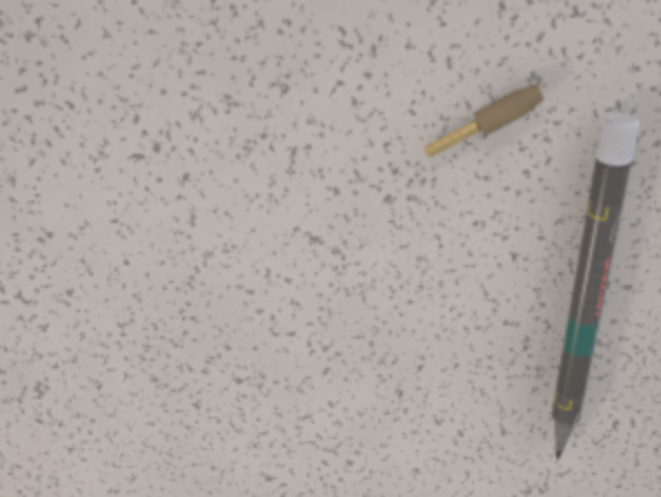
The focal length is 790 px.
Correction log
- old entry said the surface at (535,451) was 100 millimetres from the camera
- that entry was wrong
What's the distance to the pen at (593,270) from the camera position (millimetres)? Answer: Approx. 252 millimetres.
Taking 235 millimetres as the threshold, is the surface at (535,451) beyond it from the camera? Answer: Yes.
